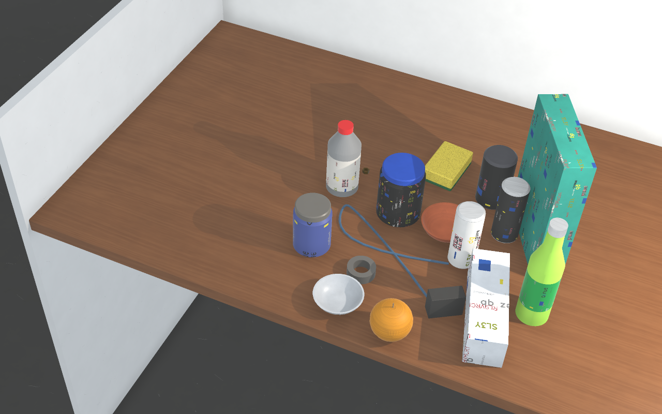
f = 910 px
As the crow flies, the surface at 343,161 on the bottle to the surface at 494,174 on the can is 0.29 metres.
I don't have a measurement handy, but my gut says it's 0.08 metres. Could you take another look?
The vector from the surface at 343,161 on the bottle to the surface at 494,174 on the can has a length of 0.29 metres.
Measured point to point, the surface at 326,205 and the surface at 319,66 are 0.59 metres apart.
